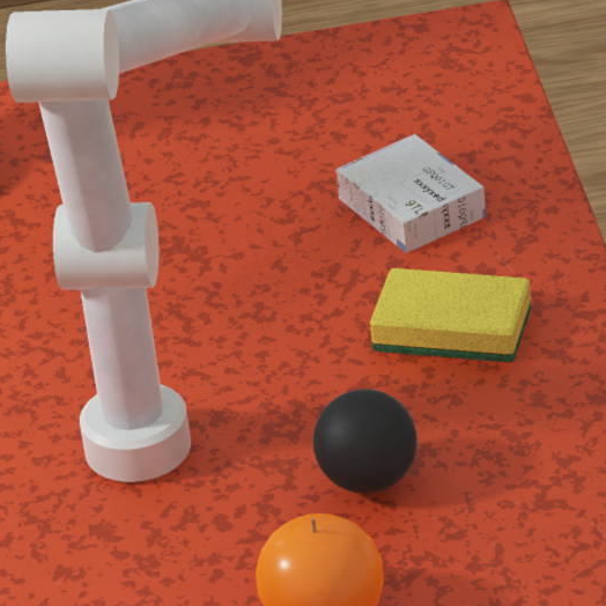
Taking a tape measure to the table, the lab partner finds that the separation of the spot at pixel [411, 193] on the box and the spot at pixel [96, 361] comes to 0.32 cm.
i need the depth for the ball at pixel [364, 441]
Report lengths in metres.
2.16 m
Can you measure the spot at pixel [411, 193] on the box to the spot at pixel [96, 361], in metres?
Roughly 0.32 m. The 0.32 cm figure must have the wrong number or unit.
